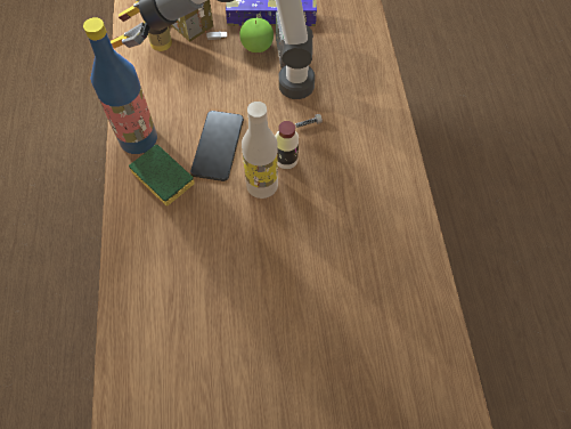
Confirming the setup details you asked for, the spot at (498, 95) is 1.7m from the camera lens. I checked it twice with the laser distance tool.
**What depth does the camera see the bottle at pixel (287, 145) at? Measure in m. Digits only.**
0.779

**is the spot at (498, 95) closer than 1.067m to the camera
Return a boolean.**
false

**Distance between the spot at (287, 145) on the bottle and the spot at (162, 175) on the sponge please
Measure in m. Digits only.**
0.184

